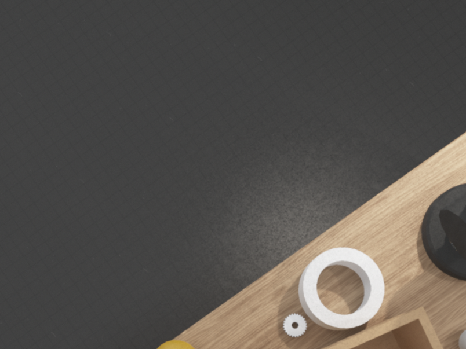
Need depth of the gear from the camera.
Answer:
Looks like 1.59 m.
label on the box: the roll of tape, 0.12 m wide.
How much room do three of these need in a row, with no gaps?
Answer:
That would be 0.36 m.
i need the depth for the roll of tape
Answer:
1.6 m.
